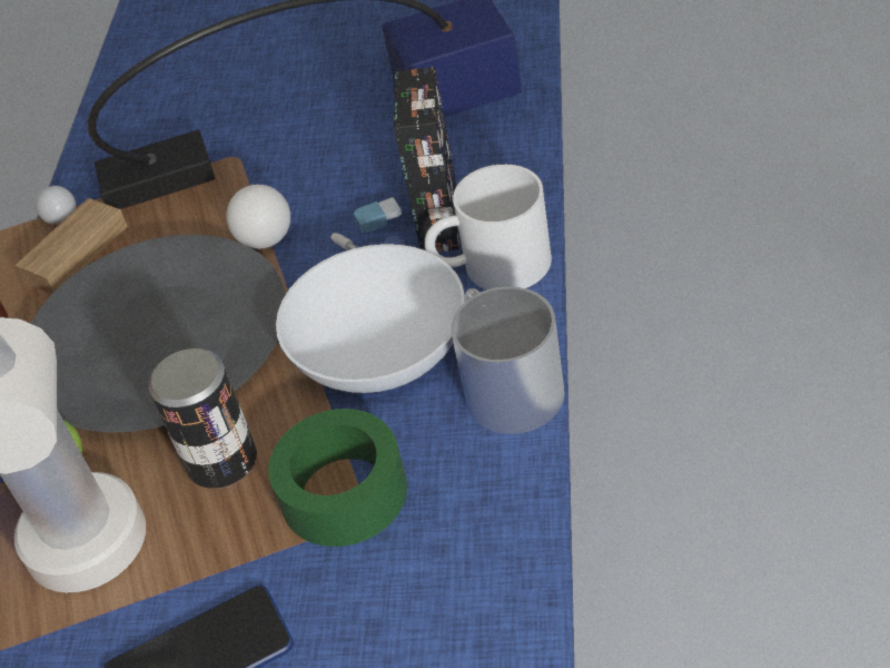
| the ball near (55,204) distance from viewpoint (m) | 1.48 |
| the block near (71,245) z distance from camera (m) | 1.44 |
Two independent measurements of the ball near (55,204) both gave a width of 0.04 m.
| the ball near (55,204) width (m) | 0.04 |
